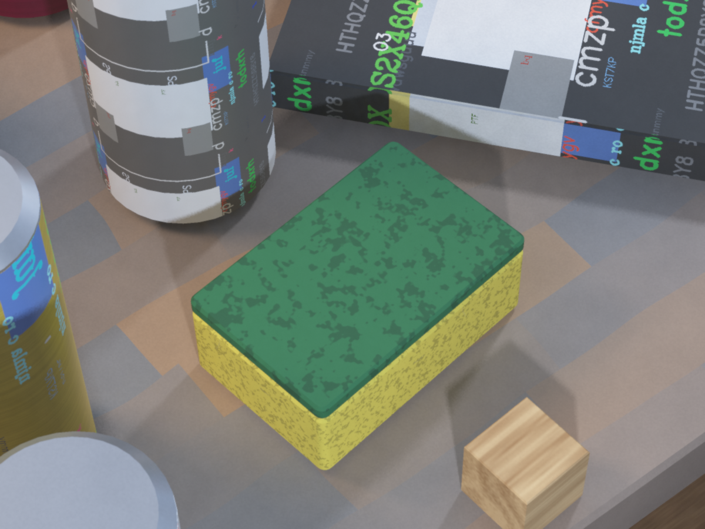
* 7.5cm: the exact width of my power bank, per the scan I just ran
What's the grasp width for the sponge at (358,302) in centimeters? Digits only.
7.1

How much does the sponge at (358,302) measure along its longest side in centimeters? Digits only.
10.2

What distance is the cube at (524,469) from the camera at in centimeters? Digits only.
56

